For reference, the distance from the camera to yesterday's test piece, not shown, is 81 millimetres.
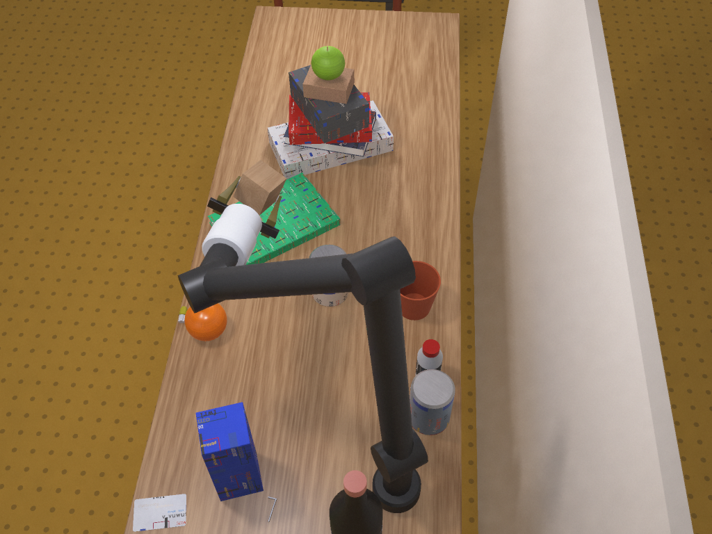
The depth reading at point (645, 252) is 2684 millimetres.
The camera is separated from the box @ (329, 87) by 1620 millimetres.
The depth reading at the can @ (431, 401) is 1297 millimetres.
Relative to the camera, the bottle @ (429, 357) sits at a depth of 1368 millimetres.
